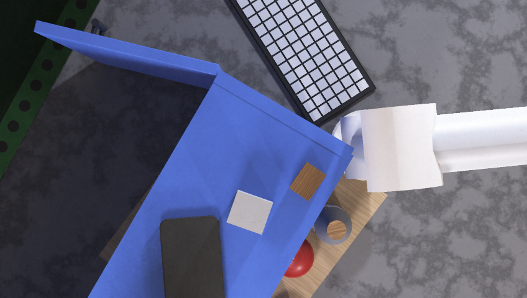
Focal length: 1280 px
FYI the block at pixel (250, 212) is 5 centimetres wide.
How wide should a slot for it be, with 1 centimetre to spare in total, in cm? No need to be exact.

6 centimetres

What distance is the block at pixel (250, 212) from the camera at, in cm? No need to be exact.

175 centimetres

